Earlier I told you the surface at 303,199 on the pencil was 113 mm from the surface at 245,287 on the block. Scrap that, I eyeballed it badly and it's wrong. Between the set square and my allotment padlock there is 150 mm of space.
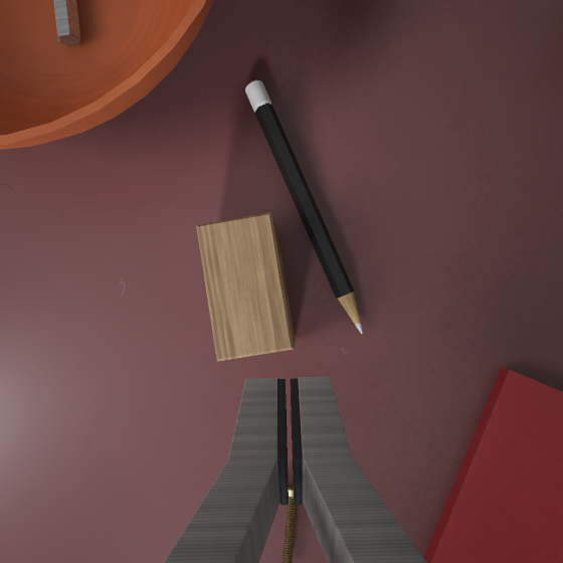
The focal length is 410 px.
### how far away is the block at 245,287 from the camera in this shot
141 mm

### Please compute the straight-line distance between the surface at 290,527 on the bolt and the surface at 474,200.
154 mm

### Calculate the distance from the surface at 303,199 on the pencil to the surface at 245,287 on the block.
50 mm

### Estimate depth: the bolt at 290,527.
166 mm

